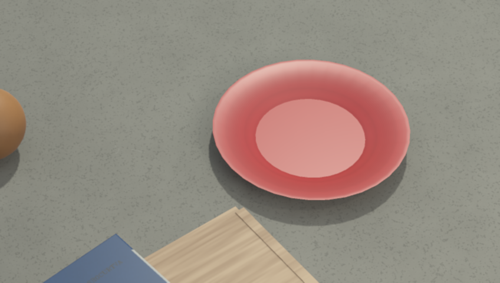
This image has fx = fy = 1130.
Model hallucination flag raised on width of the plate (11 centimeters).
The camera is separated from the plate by 89.7 centimeters.
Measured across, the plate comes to 15.3 centimeters.
